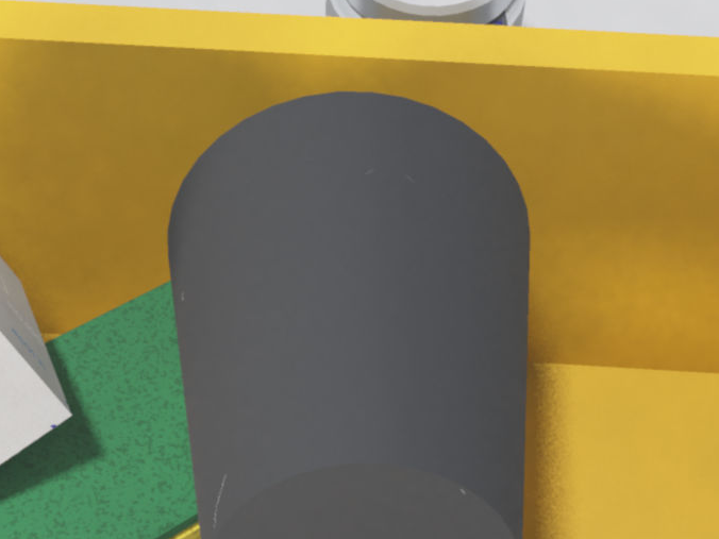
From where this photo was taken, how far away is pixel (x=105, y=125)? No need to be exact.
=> 21in.
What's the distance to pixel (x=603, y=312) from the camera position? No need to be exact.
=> 24in.
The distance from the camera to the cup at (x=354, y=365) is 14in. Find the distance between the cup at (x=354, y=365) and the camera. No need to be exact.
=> 14in.
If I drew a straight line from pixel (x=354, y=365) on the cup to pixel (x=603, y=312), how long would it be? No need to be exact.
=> 9in.
